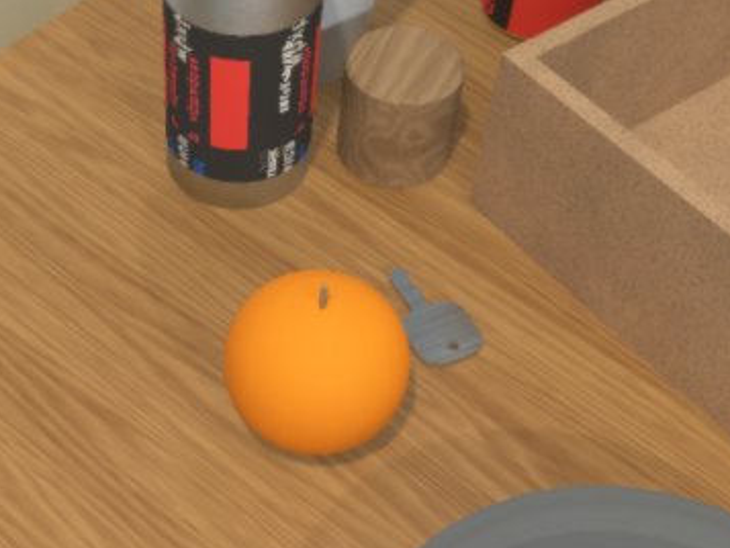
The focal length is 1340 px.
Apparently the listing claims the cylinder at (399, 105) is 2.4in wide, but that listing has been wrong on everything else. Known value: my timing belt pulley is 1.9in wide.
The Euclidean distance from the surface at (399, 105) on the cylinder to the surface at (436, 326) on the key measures 3.4in.
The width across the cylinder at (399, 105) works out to 1.7in.
